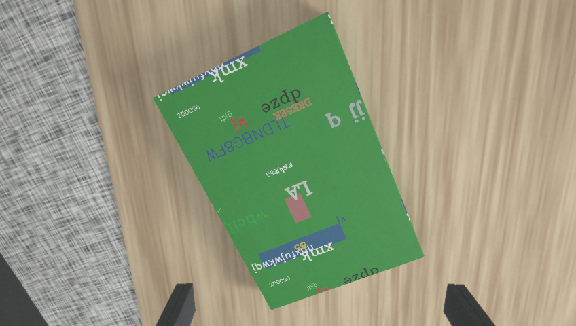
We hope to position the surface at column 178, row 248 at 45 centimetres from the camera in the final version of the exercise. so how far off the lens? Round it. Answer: 30 centimetres
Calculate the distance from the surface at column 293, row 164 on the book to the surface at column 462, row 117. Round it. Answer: 13 centimetres
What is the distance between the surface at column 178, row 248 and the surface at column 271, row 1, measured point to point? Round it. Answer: 21 centimetres
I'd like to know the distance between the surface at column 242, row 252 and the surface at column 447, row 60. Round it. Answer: 21 centimetres
